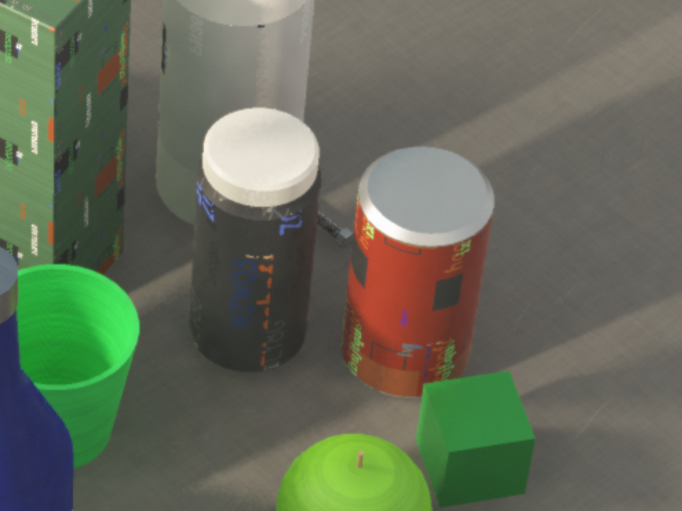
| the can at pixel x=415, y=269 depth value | 5.1 ft. |
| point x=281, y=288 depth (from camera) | 5.2 ft. |
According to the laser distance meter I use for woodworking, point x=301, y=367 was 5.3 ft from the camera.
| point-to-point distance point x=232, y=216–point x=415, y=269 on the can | 0.3 ft. |
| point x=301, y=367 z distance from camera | 5.3 ft. |
